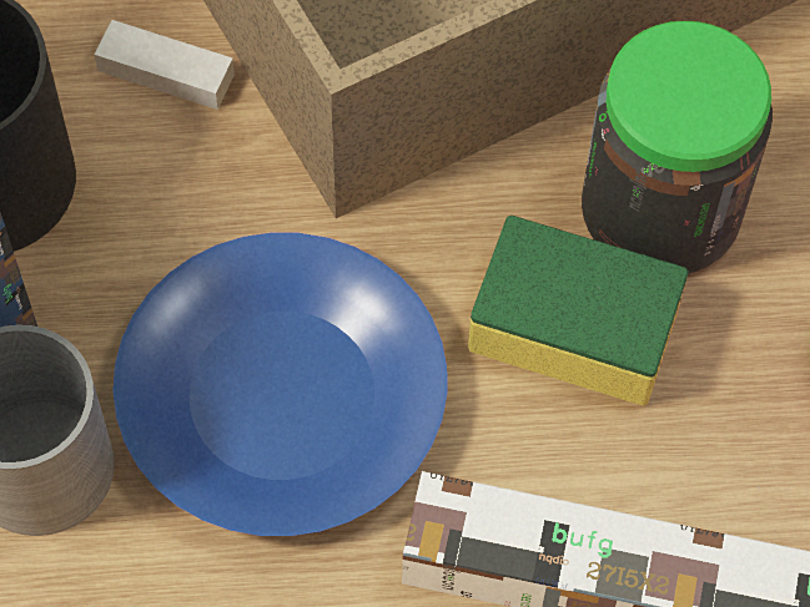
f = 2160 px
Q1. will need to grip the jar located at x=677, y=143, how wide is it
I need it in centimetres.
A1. Close to 8 cm.

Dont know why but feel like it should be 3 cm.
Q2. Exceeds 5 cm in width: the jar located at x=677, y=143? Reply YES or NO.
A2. YES

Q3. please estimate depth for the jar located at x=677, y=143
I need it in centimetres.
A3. Depth: 99 cm.

